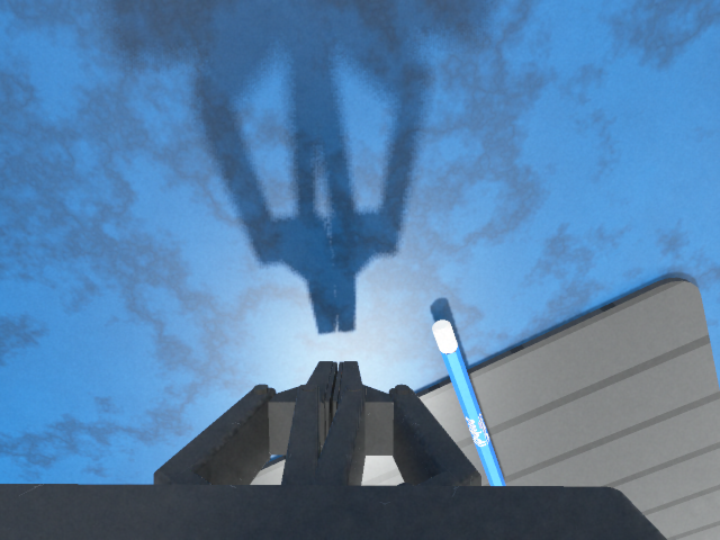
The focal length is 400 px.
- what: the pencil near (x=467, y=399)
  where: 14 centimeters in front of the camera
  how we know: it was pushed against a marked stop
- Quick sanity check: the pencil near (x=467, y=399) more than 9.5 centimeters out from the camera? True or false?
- true
